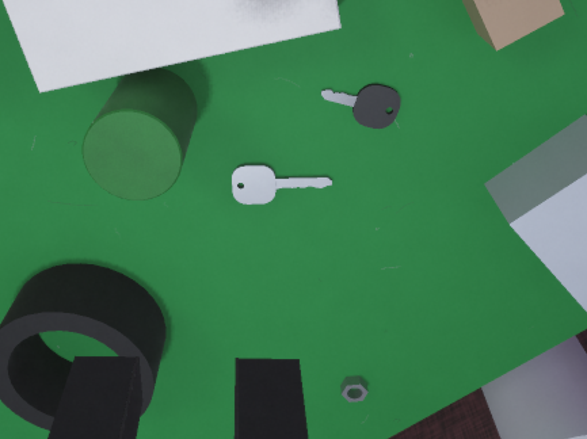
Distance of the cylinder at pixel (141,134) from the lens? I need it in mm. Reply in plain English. The scene depth at the cylinder at pixel (141,134) is 272 millimeters.
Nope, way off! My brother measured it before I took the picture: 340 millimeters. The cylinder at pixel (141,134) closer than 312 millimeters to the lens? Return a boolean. false
